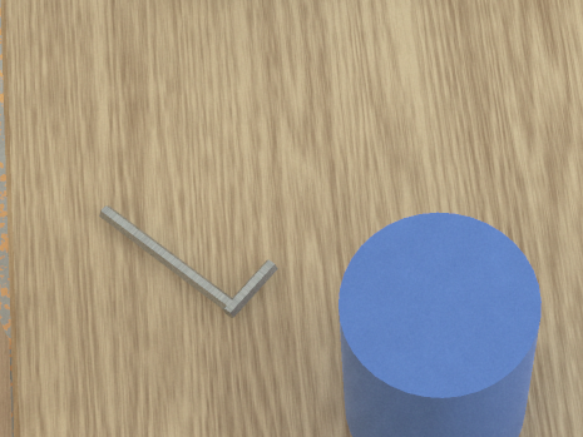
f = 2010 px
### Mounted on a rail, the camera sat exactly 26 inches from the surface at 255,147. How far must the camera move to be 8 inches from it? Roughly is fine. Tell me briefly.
That would be 18 inches.

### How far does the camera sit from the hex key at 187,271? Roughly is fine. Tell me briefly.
The camera is 25 inches from the hex key at 187,271.

